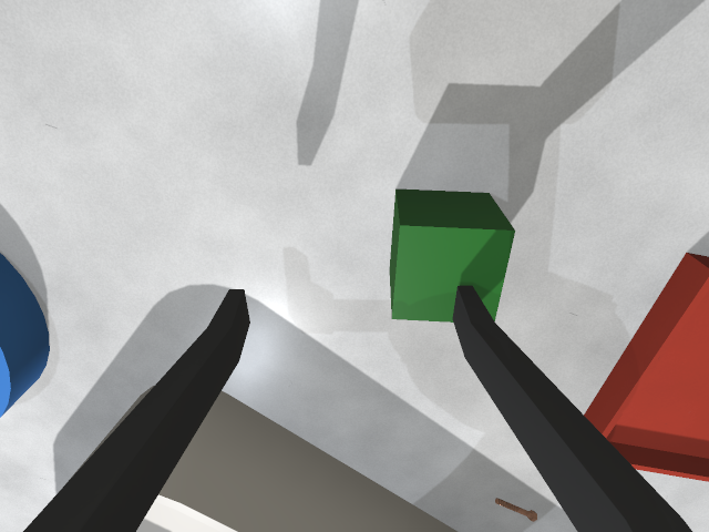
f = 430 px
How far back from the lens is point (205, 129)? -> around 0.15 m
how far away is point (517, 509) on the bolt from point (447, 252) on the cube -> around 0.18 m
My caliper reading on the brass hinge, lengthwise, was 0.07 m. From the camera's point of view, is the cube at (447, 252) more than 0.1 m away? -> yes
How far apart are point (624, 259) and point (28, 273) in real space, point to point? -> around 0.24 m
